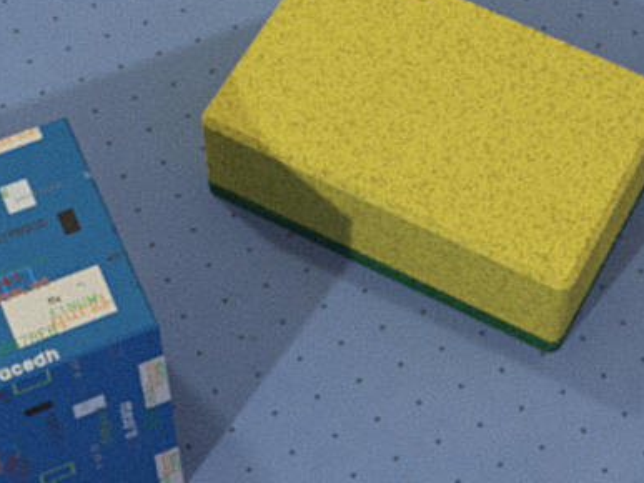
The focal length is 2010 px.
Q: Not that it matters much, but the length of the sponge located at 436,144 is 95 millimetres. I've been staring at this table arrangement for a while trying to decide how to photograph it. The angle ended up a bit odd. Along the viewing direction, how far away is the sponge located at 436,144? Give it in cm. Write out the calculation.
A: Real size = 9.5 cm (from the question)
Edges: (248, 49), (623, 227)
Size in pixels = √((623 − 248)² + (227 − 49)²) = 415 px
Depth = focal length × real size ÷ size in pixels = 2010 × 9.5 ÷ 415 = 46.0 cm
